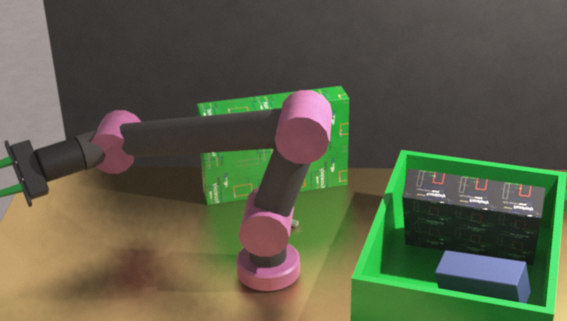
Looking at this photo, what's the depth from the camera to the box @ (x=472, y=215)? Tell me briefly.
Estimated at 1.51 m.
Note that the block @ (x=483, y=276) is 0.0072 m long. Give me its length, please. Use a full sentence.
Roughly 0.14 m. The 0.0072 m figure must have the wrong number or unit.
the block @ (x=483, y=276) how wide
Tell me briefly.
The block @ (x=483, y=276): about 0.06 m.
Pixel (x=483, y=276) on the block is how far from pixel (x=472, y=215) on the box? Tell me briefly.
Close to 0.16 m.
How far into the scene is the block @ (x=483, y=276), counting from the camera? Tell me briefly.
Somewhere near 1.38 m.
